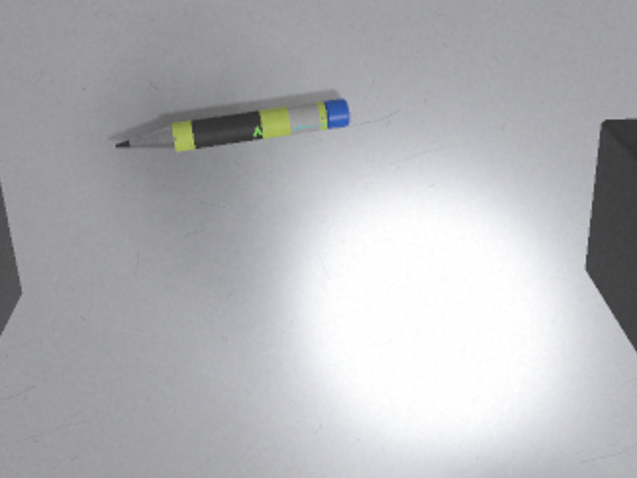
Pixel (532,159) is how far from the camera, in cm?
39 cm

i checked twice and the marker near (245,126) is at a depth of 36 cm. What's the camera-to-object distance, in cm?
36 cm

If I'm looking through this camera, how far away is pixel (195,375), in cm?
39 cm

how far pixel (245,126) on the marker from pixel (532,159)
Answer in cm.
13 cm

